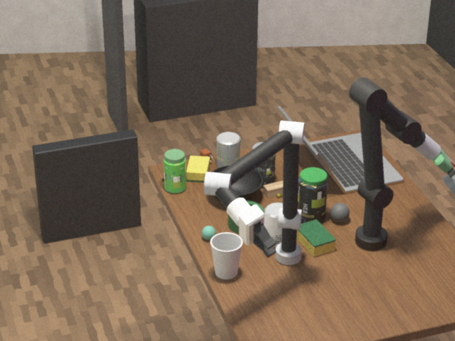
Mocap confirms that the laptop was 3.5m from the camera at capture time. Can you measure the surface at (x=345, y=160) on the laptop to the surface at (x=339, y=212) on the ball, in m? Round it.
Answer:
0.3
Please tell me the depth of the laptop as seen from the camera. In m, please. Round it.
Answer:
3.5
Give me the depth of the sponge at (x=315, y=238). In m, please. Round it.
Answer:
3.1
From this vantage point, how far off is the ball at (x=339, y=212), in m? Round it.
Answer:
3.2
